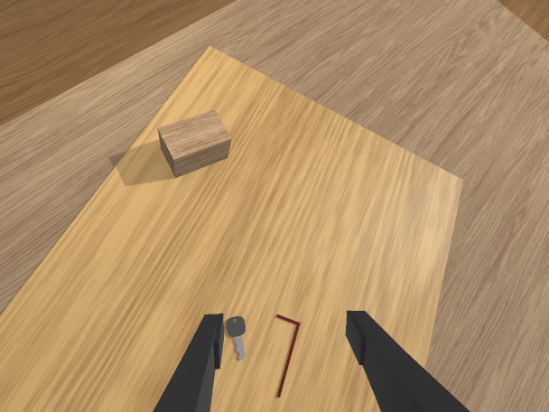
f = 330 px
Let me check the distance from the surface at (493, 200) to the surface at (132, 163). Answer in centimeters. About 52.2 cm, straight-line.
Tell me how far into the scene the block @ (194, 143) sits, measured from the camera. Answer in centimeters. Its depth is about 36.8 cm.
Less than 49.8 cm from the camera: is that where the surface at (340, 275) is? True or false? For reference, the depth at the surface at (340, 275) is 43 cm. true
